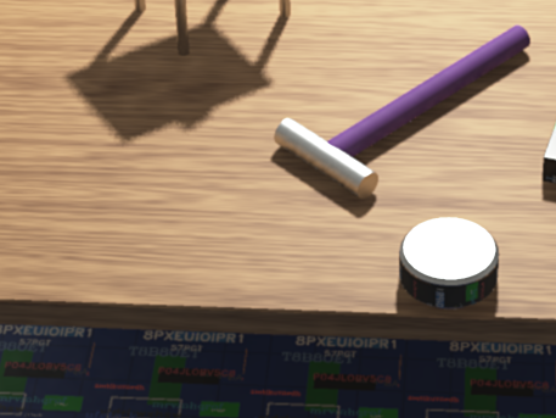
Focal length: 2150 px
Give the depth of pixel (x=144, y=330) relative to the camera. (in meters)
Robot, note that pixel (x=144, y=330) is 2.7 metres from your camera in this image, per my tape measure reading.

2.7 metres

